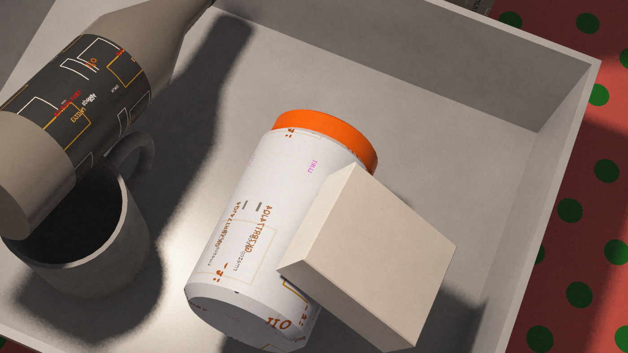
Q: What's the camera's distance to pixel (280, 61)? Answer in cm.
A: 65.3
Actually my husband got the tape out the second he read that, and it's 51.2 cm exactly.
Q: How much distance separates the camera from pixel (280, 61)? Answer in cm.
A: 51.2
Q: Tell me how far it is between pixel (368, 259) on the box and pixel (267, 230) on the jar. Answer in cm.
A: 4.9
